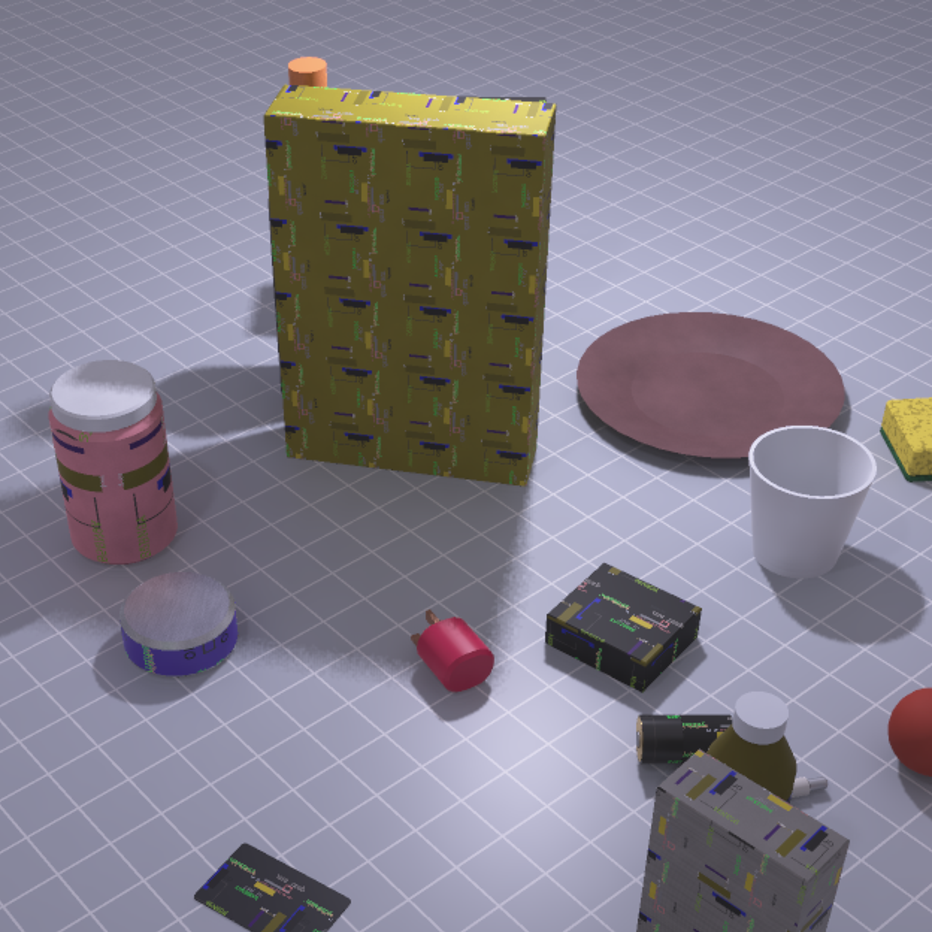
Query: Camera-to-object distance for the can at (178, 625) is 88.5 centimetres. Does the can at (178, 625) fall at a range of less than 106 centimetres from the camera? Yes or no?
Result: Yes
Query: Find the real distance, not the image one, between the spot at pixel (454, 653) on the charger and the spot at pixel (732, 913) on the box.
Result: Roughly 25.9 centimetres
